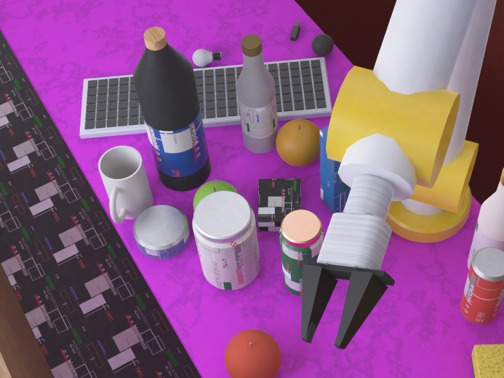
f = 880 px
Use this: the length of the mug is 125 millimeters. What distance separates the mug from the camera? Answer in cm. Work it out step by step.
Real size ≈ 12.5 cm (from the question)
Edges: (115, 147), (135, 218)
Size in the image = √((135 - 115)² + (218 - 147)²) = 74 px
Distance from the camera = focal length × real size / size in the image = 880 × 12.5 / 74 = 148.6 cm
